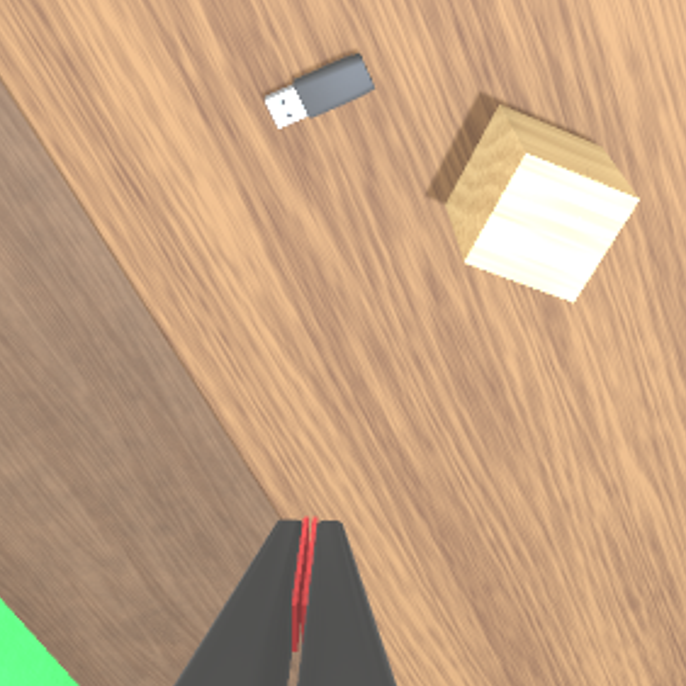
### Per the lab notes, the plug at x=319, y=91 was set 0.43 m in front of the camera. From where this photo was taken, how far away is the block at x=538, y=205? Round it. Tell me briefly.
Depth: 0.42 m.

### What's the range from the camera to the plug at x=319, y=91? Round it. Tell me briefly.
Depth: 0.43 m.

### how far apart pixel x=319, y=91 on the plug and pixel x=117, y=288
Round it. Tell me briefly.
Straight line: 1.43 m.

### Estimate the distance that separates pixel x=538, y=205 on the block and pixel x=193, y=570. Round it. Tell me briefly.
Straight line: 1.94 m.

